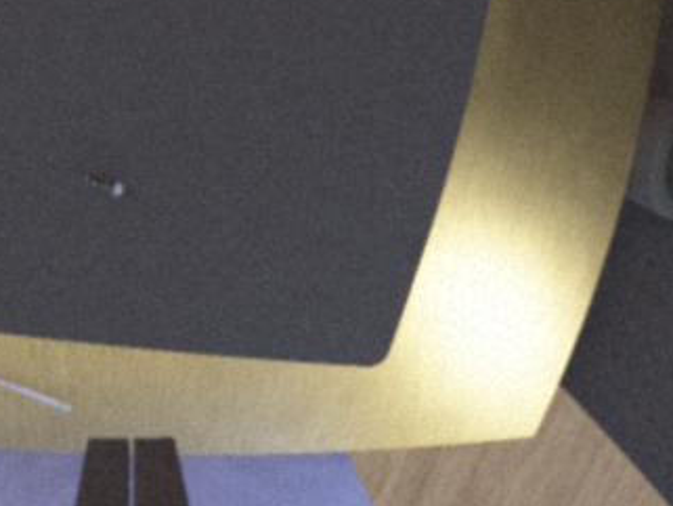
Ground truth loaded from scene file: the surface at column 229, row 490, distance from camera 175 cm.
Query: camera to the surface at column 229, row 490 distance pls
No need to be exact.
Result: 175 cm
